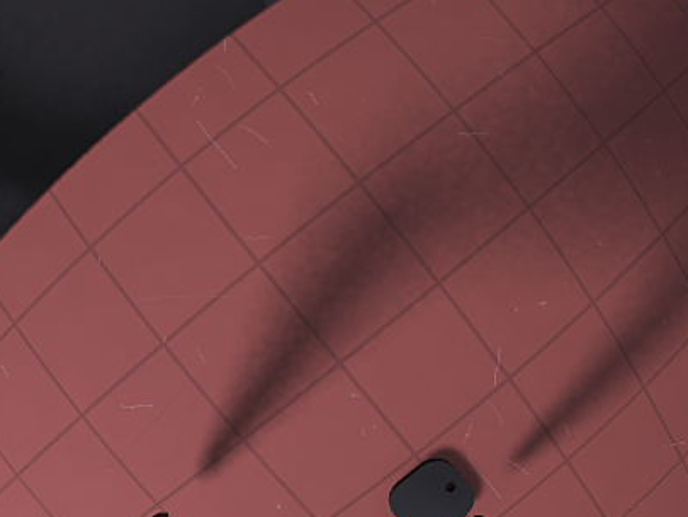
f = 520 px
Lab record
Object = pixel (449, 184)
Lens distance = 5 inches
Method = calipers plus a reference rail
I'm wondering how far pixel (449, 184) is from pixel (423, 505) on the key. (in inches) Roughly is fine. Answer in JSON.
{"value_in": 3}
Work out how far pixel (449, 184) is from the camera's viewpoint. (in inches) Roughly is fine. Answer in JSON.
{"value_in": 5}
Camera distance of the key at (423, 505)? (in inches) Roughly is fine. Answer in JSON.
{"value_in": 5}
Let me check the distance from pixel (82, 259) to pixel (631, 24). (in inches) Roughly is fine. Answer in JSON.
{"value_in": 7}
